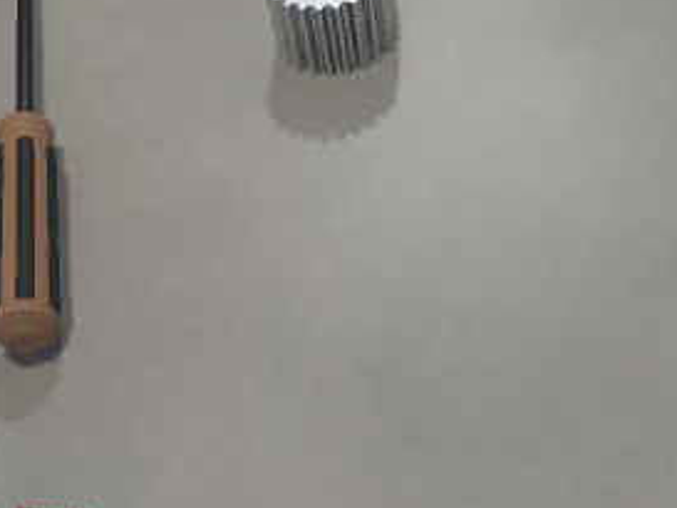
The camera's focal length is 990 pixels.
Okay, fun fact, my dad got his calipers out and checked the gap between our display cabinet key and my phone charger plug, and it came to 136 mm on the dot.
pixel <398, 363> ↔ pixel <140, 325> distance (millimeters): 43
